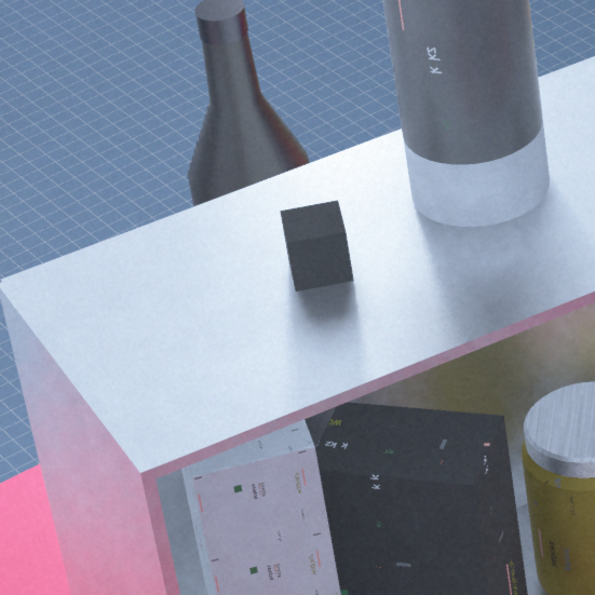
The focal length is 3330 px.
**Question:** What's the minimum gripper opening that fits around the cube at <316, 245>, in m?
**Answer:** 0.03 metres

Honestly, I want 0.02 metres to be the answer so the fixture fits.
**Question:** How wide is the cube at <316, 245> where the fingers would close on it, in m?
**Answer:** 0.03 metres

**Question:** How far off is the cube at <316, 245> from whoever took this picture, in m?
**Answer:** 1.74 metres

